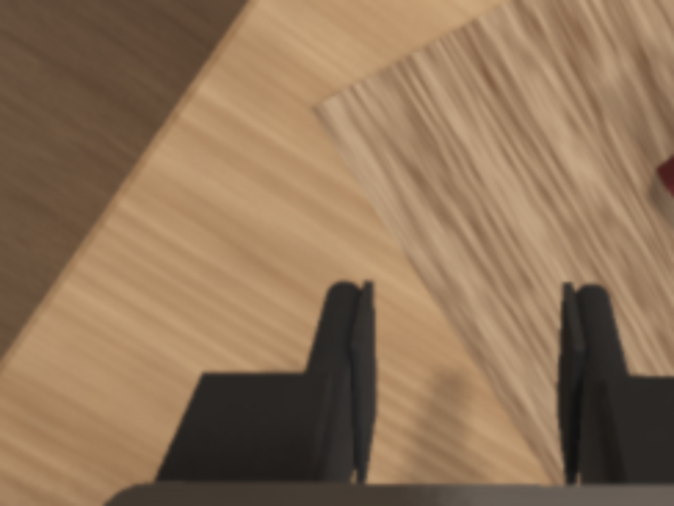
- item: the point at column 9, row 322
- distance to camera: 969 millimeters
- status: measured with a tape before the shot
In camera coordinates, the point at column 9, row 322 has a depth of 969 millimeters.
